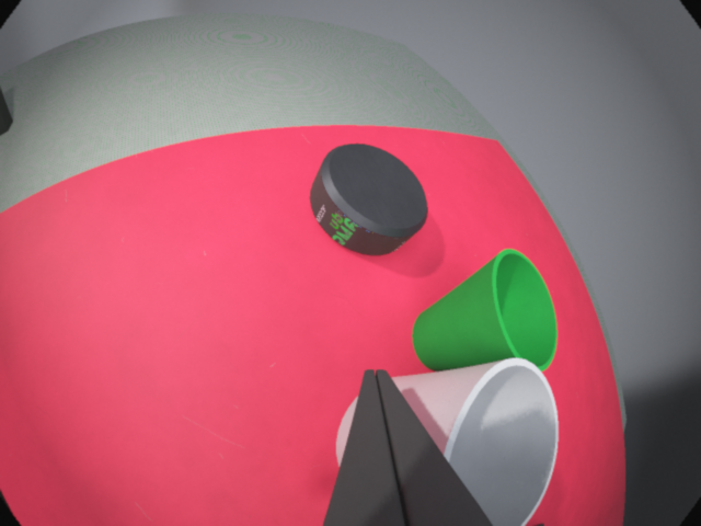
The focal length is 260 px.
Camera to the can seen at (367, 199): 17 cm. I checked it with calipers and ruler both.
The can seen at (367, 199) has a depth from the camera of 17 cm.
